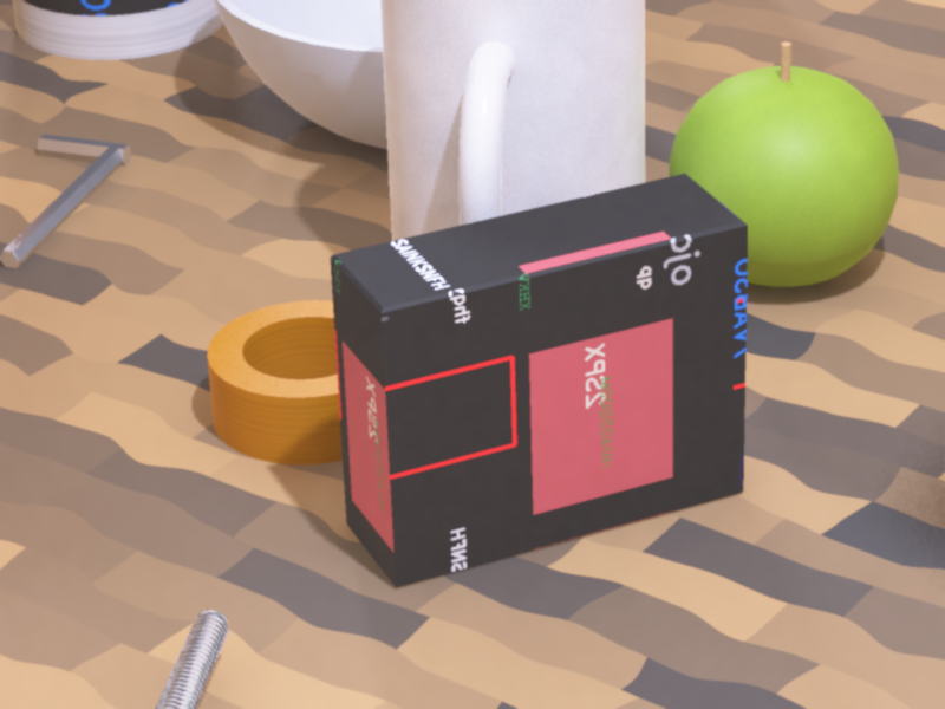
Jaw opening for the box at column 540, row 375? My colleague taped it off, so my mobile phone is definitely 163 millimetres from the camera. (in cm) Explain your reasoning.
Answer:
Depth ≈ 67.8 cm
Edge pixels: (341, 426), (746, 332)
Apparent size = sqrt((746 - 341)^2 + (426 - 332)^2) = 416 px
Focal length ≈ 2960 px
True size = depth * apparent size / focal length = 67.8 * 416 / 2960 = 9.5 cm
